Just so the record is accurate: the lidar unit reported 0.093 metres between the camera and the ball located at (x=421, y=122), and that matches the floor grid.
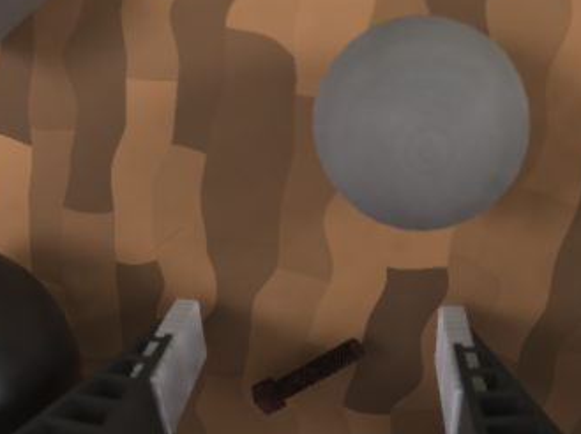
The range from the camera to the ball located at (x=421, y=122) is 0.093 metres.
